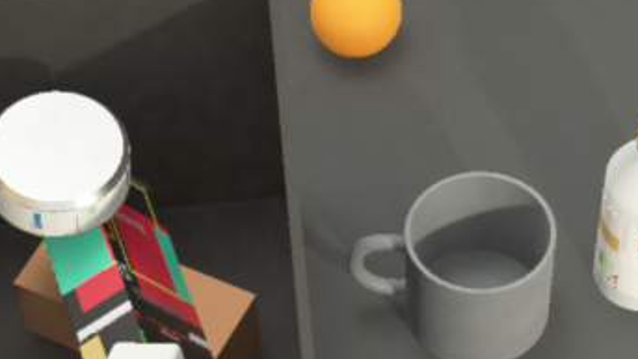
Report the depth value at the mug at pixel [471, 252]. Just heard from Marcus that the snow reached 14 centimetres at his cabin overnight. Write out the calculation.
Actual size ≈ 11.1 cm
Opposite edges: (408, 321), (551, 214)
Apparent size = √((551 − 408)² + (321 − 214)²) = 179 px
Focal length ≈ 1960 px
Depth = focal length × actual size / apparent size = 1960 × 11.1 / 179 = 121.5 cm
